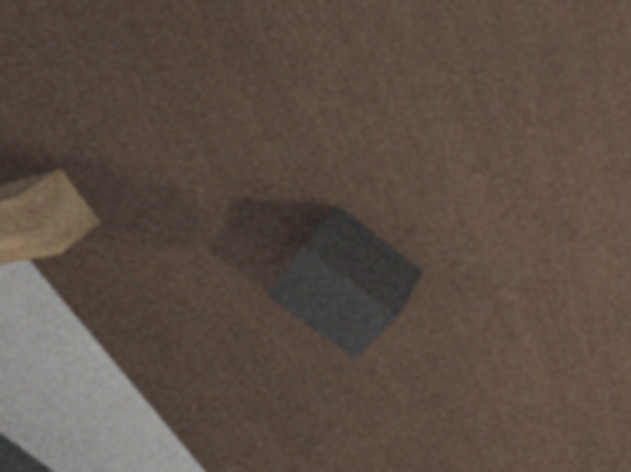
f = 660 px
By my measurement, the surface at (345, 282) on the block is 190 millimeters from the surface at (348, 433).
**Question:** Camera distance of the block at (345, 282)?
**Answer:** 339 millimeters

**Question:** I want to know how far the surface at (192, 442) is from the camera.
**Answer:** 589 millimeters

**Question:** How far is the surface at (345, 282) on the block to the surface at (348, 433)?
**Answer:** 190 millimeters

